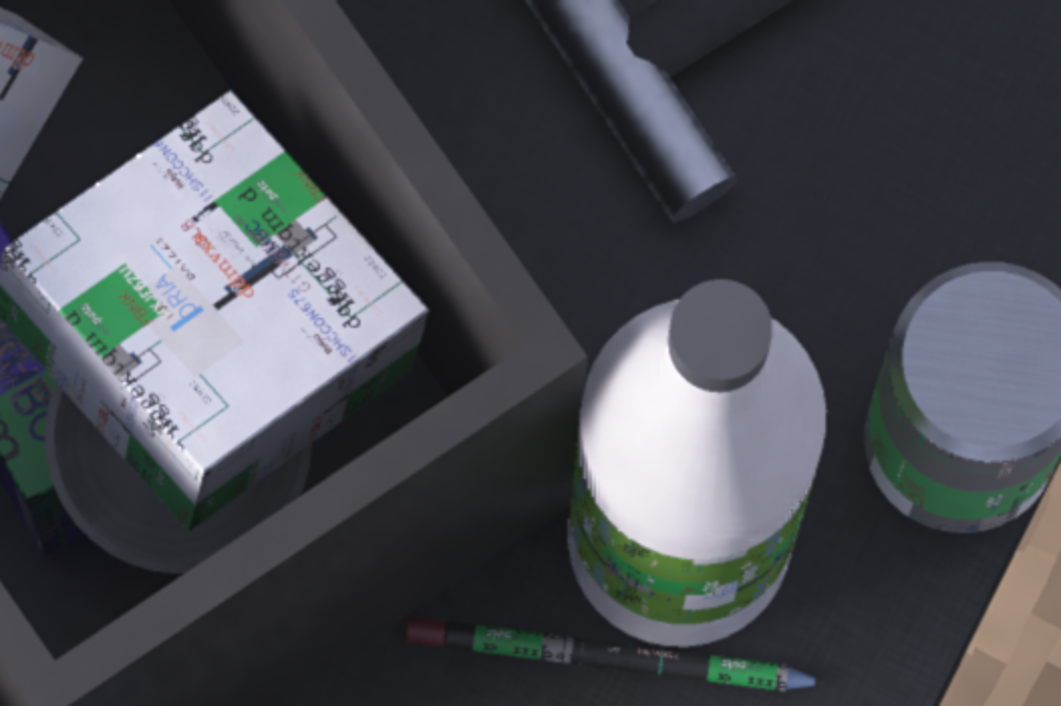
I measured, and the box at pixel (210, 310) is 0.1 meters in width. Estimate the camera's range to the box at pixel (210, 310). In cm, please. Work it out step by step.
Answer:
True size = 10.0 cm (as stated)
Opposite edges: (86, 416), (329, 202)
Size in the image = √((329 − 86)² + (416 − 202)²) = 324 px
Focal length ≈ 6090 px
Distance = focal length × true size ÷ size in the image = 6090 × 10.0 ÷ 324 = 188.0 cm
